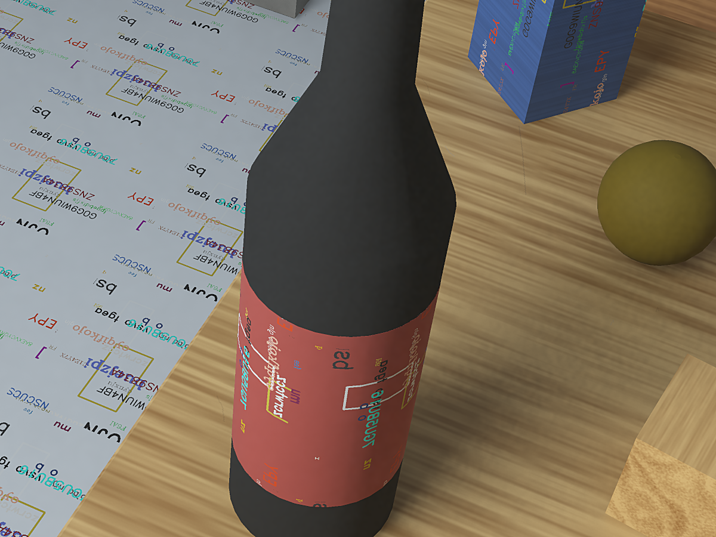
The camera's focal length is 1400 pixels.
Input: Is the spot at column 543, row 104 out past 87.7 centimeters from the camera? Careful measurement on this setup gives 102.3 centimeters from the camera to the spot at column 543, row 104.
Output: Yes.
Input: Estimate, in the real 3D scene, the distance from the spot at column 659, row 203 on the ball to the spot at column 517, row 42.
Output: 18.8 centimeters.
